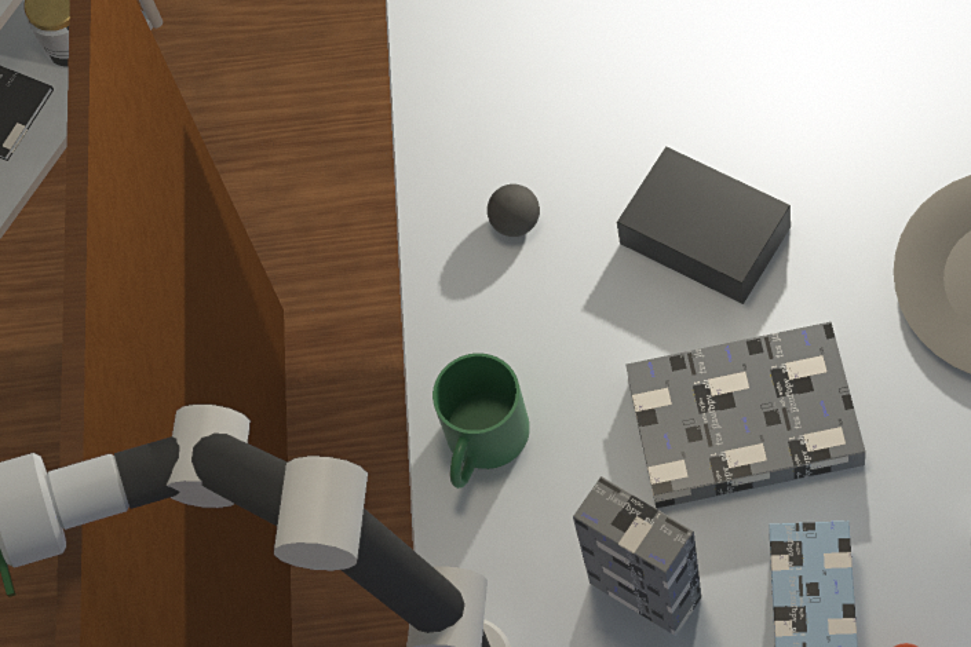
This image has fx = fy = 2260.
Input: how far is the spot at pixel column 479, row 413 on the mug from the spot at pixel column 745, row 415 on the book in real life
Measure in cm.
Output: Somewhere around 25cm.
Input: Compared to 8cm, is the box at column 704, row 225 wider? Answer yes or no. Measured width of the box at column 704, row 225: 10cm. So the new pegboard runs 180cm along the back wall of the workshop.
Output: yes
